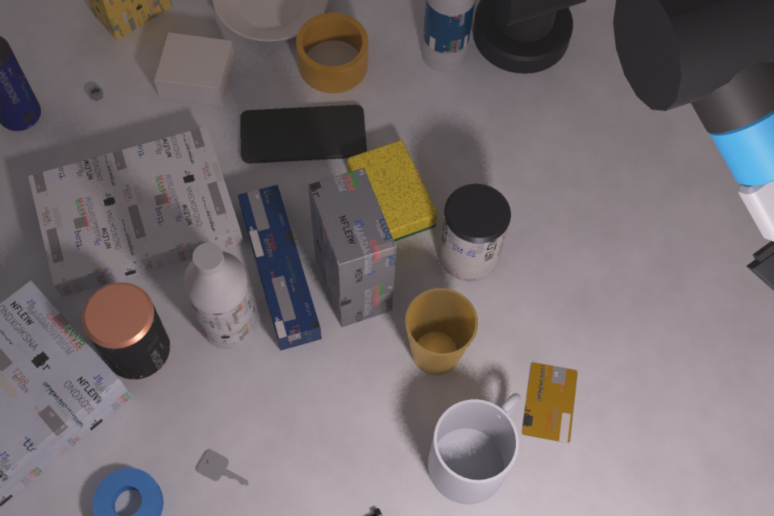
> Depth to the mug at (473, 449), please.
I'd say 1.118m.
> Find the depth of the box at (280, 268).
Its depth is about 1.168m.
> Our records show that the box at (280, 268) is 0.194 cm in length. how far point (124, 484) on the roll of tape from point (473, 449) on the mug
Estimated: 0.374m.
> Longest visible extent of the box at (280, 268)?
That 0.194 cm doesn't fit this picture. I'd estimate 0.194m.
